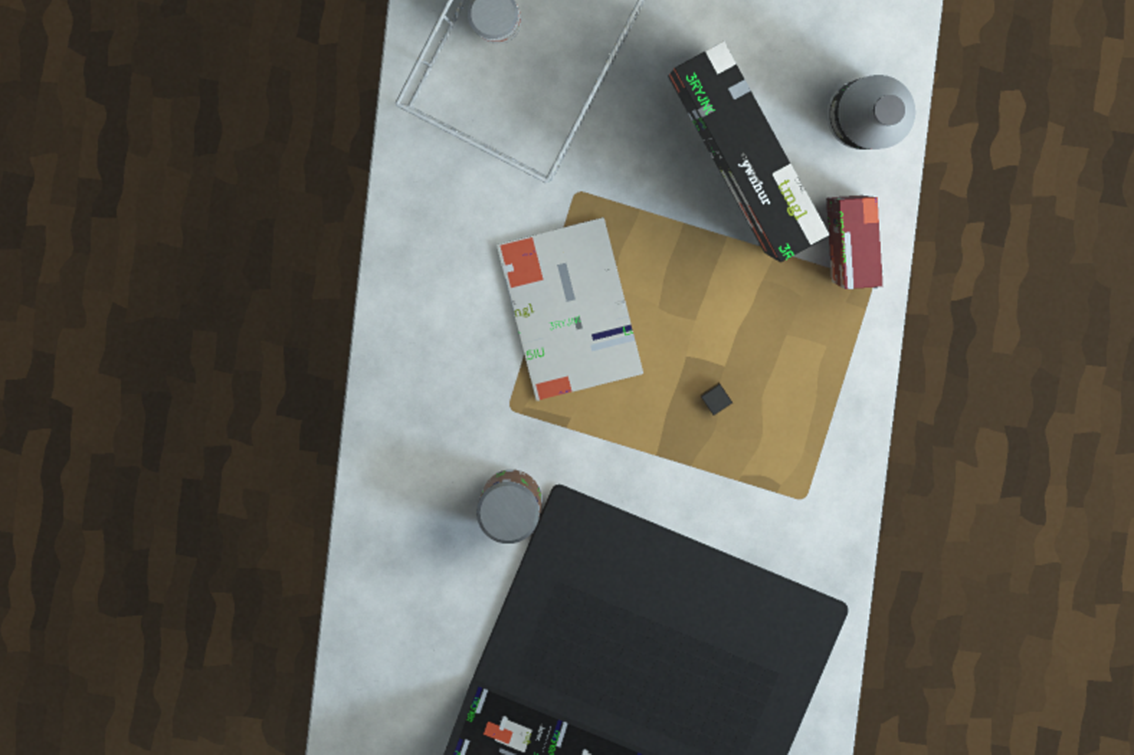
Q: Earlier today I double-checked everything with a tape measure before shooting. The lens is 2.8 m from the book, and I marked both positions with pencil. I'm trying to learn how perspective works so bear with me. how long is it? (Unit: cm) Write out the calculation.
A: Depth ≈ 280.0 cm (as stated)
Edges: (550, 232), (589, 385)
Size in the image = √((589 - 550)² + (385 - 232)²) = 158 px
Focal length ≈ 2770 px
True size = depth × size in the image / focal length = 280.0 × 158 / 2770 = 16.0 cm
